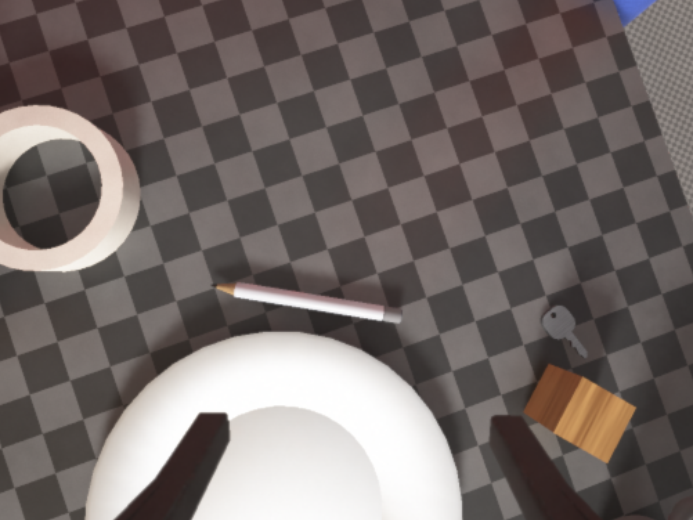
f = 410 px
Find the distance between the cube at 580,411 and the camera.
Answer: Roughly 24.6 cm
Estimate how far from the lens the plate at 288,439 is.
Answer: Roughly 27 cm
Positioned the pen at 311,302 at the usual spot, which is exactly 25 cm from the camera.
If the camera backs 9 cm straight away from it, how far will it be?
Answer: 34 cm
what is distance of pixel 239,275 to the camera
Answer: Roughly 25.7 cm
